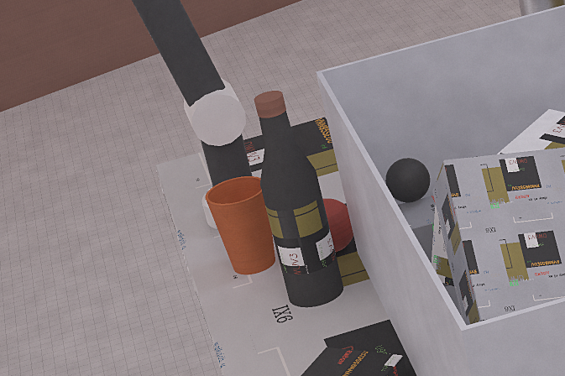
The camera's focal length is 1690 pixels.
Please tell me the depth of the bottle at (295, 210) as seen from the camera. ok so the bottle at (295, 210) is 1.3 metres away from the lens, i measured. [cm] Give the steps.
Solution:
Distance = 130.0 cm, as given
Answer: 130.0 cm
